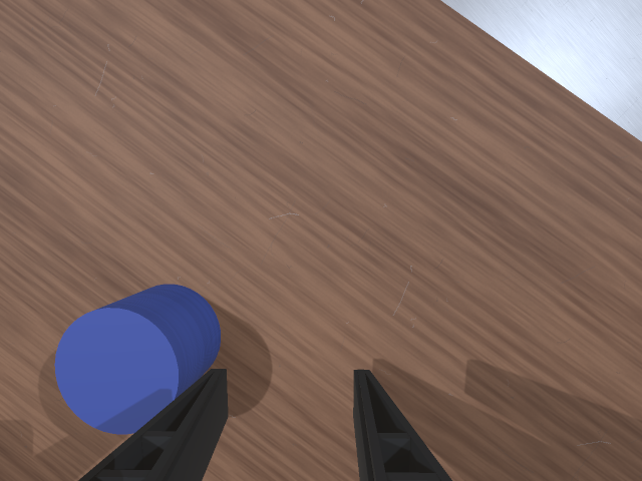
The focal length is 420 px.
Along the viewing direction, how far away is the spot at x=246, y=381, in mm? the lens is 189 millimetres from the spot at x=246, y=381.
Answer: 189
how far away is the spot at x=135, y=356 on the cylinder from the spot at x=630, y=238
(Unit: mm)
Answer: 192
